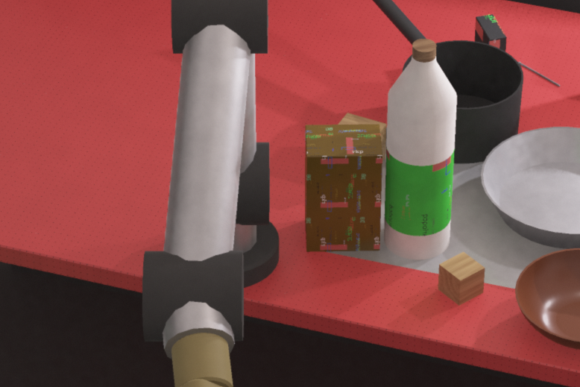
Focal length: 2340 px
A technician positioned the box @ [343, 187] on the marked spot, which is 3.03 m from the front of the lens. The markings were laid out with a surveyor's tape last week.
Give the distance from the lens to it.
3.03 m
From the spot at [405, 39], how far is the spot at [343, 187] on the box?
roughly 0.53 m
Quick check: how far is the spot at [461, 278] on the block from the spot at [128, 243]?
roughly 0.45 m
